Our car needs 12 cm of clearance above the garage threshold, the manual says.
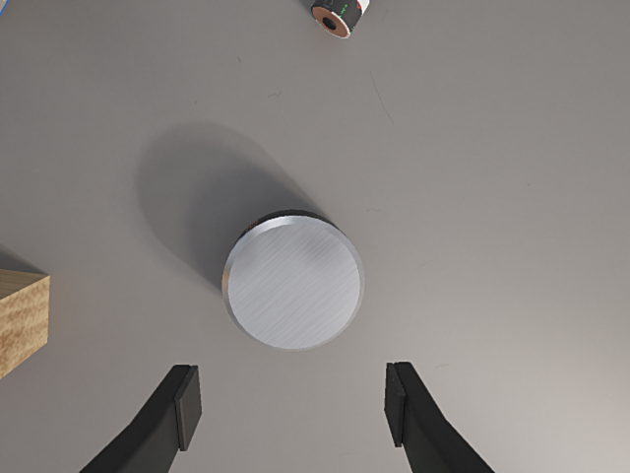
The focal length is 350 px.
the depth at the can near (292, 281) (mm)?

205 millimetres.

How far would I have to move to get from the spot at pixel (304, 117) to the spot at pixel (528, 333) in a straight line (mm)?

231 millimetres.

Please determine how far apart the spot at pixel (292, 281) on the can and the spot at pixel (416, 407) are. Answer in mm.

115 millimetres.

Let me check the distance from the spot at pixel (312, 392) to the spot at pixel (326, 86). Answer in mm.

213 millimetres.

